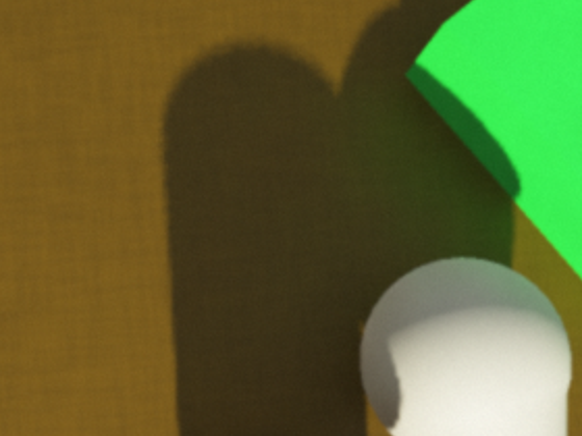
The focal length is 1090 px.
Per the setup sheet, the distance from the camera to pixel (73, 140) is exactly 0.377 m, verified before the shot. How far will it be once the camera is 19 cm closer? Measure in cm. 18.7 cm.
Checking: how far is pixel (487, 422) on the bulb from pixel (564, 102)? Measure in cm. 10.5 cm.
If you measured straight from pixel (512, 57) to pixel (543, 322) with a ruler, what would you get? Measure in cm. 8.6 cm.
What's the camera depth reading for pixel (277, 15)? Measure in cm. 39.7 cm.
